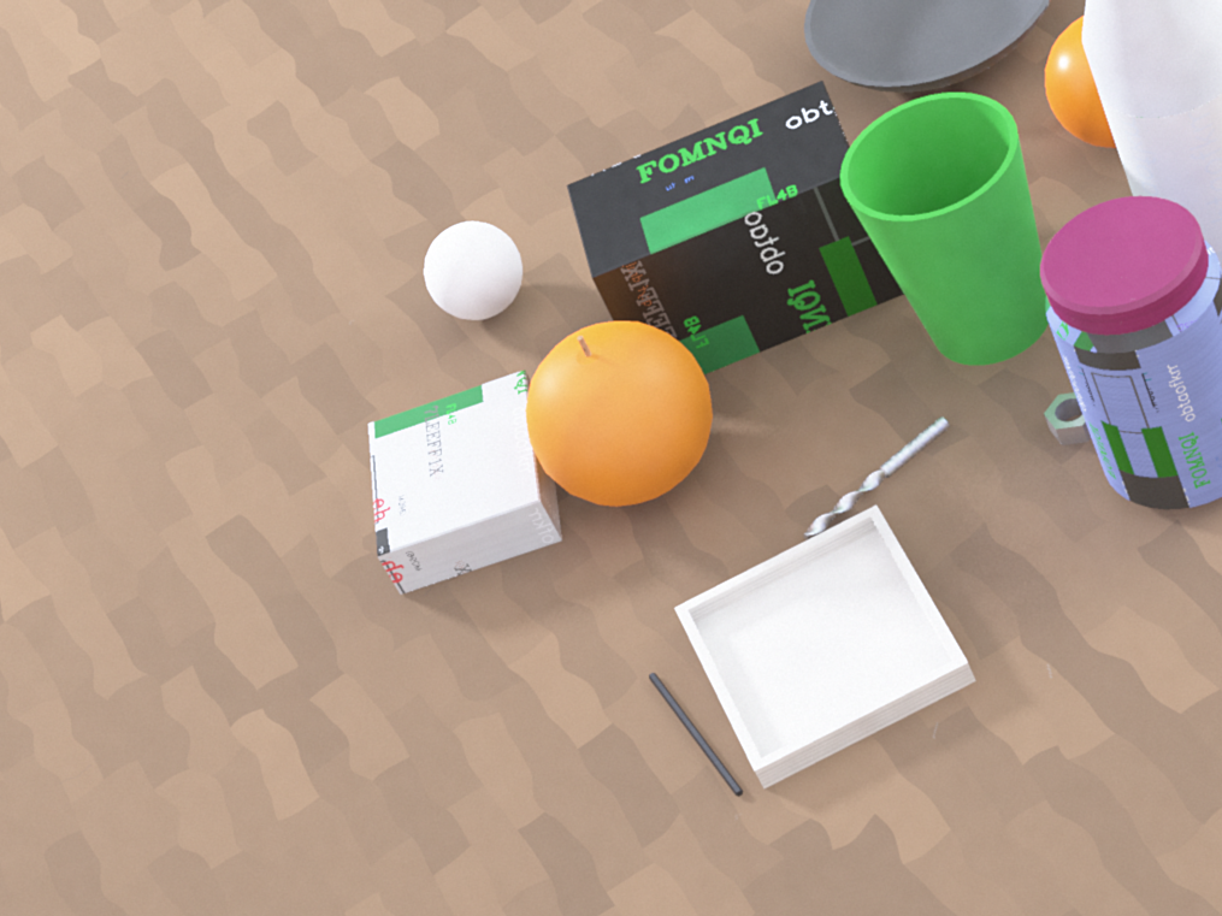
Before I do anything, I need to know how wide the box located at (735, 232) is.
About 11 cm
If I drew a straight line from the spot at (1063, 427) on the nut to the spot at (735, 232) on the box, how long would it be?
About 17 cm
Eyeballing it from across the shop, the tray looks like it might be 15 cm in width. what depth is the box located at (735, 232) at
About 140 cm
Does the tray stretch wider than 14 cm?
Nope
